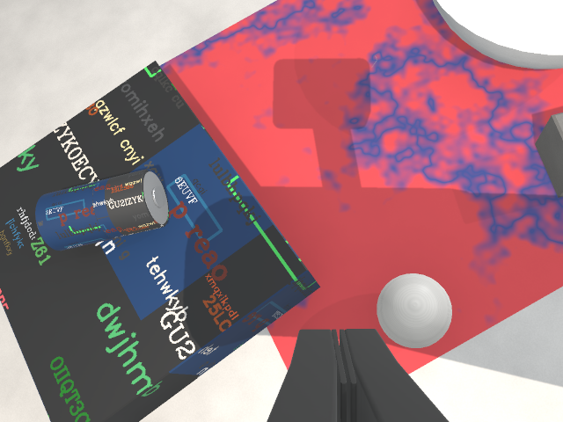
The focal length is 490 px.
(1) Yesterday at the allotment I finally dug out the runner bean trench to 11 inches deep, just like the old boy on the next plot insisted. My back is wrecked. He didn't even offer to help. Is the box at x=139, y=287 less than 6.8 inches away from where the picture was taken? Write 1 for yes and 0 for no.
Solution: 0
